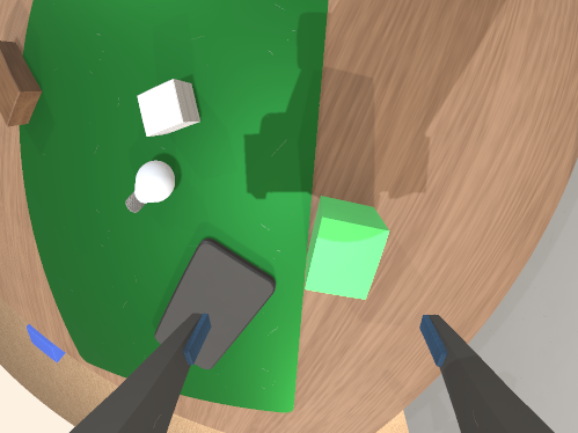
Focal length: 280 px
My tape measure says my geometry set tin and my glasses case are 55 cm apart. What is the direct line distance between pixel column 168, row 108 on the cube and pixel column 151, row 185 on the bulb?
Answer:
5 cm
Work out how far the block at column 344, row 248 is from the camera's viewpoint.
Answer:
16 cm
